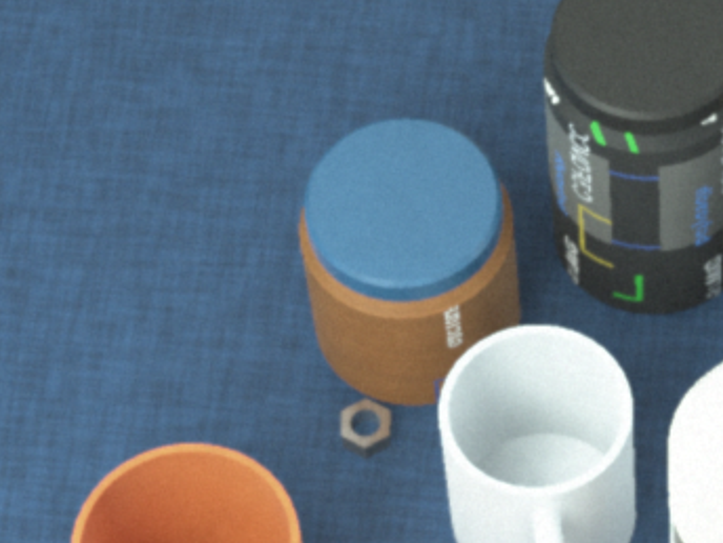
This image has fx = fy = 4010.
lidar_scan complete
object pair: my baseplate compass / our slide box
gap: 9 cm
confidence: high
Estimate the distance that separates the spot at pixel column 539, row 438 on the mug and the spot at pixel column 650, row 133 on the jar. 15 cm
